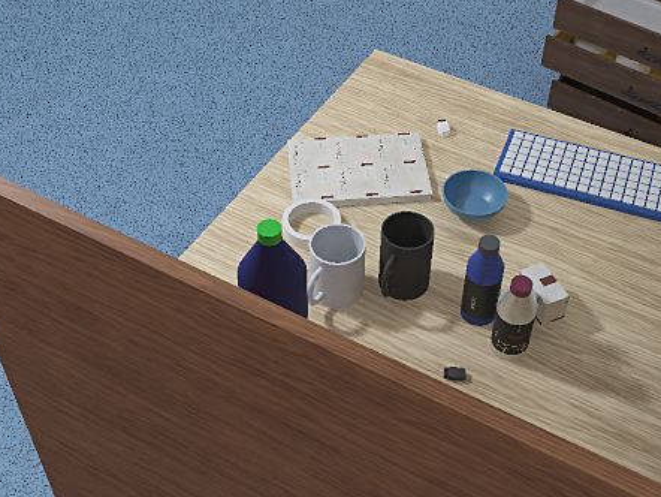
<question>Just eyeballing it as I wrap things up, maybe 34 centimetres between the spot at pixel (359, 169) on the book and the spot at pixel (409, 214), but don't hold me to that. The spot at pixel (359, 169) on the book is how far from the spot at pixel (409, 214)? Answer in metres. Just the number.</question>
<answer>0.23</answer>
